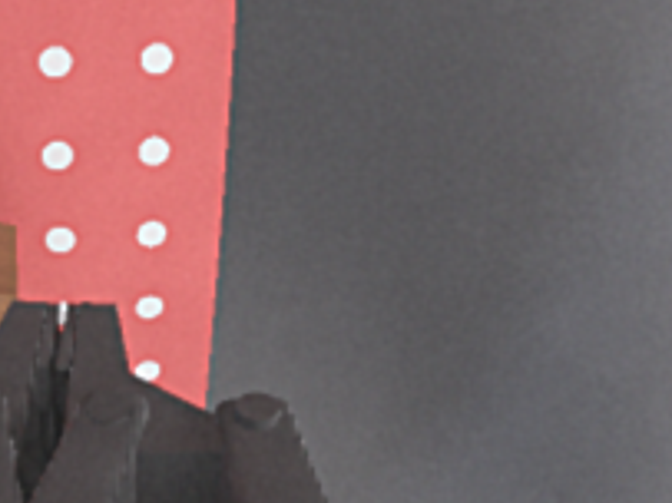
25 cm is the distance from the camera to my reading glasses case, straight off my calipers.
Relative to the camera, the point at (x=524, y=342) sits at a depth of 31.6 cm.
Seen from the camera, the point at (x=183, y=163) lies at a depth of 20.5 cm.
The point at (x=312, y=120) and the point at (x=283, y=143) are 1.1 cm apart.
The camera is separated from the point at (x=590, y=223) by 29.4 cm.
